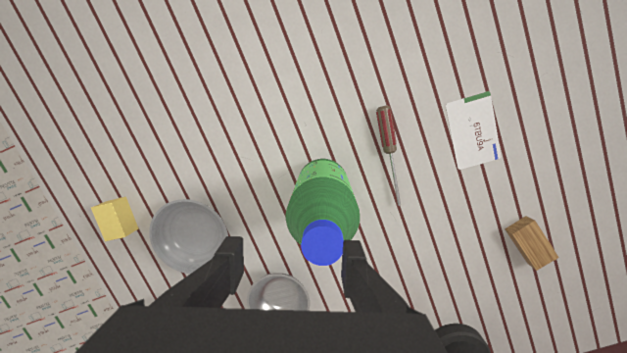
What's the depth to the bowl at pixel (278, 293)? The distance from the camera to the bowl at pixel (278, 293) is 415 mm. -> 415 mm.
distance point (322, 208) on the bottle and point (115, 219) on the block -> Approximately 301 mm.
